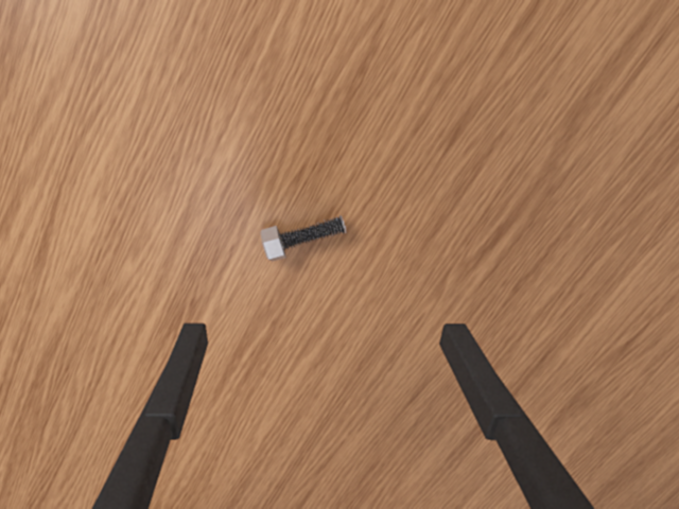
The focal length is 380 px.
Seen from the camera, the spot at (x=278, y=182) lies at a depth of 9.1 inches.
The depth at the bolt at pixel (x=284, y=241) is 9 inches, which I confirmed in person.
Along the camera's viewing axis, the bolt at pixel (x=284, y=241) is 9 inches out.
